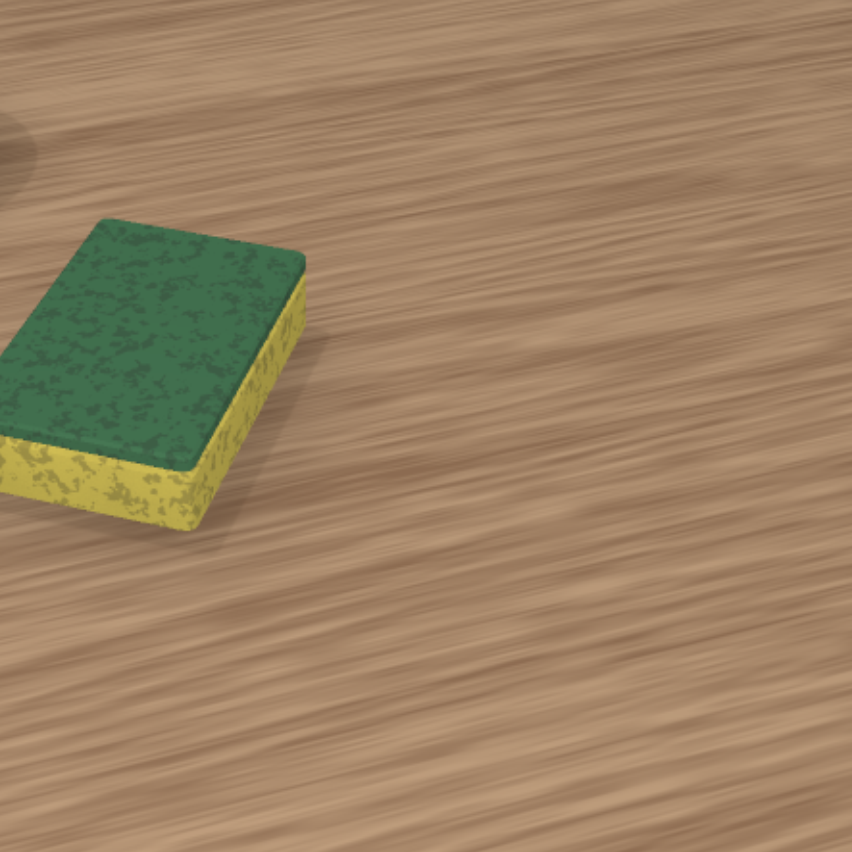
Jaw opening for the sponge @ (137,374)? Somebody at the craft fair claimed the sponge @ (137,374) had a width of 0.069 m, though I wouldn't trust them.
about 0.08 m
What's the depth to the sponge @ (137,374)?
about 0.59 m
